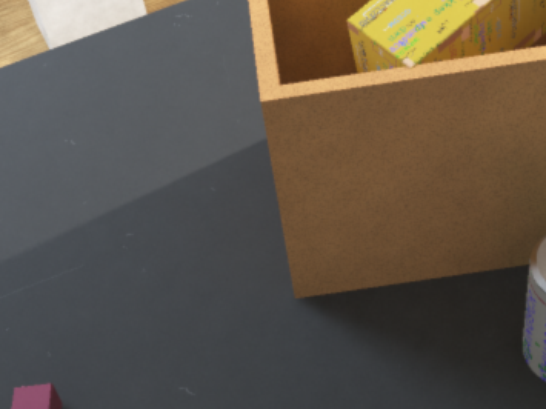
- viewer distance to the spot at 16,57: 102.7 inches.
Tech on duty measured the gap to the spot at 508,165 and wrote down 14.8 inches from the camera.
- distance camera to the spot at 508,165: 14.8 inches.
